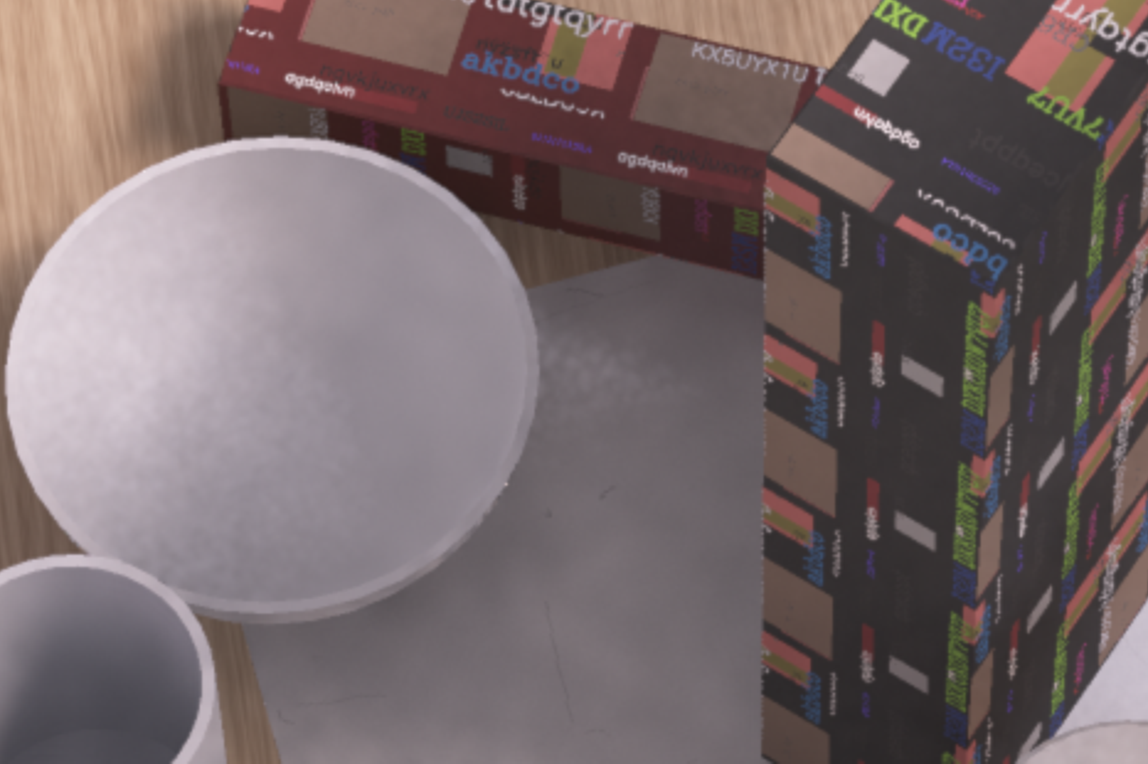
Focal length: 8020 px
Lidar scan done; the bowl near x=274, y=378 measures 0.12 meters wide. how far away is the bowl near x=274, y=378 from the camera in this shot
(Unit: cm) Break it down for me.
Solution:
Actual size ≈ 12.0 cm (your figure)
Edge pixels: (50, 252), (497, 497)
Apparent size = √((497 − 50)² + (497 − 252)²) = 510 px
Depth = focal length × actual size ÷ apparent size = 8020 × 12.0 ÷ 510 = 188.7 cm
